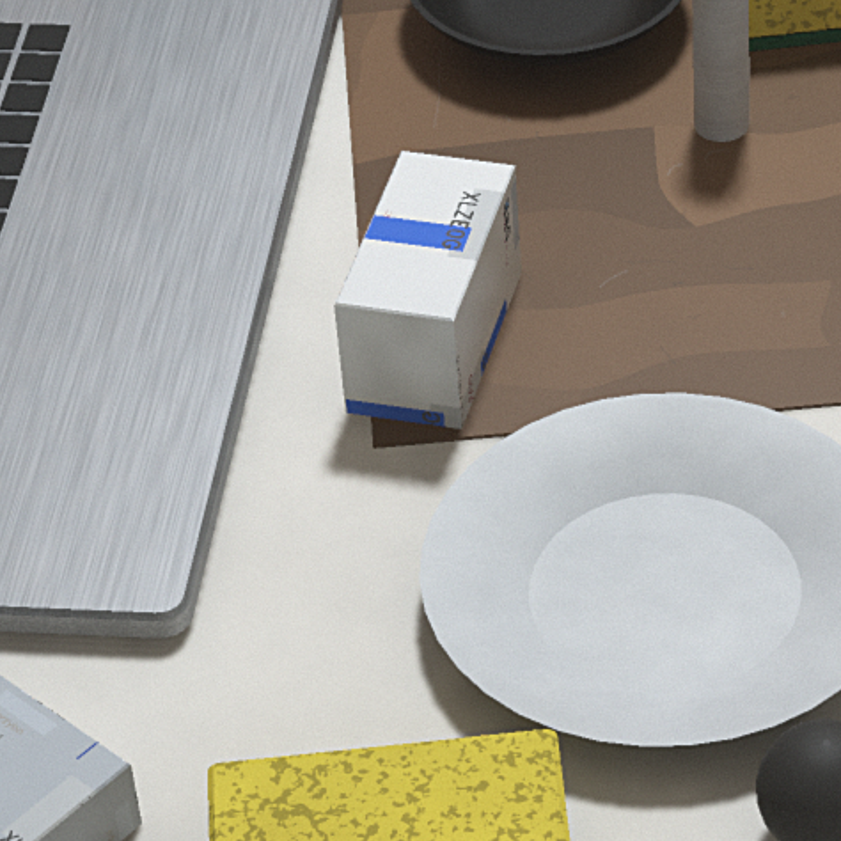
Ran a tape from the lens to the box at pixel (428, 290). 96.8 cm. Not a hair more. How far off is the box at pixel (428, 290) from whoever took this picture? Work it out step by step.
Distance from the camera = 96.8 cm (your figure)
Answer: 96.8 cm
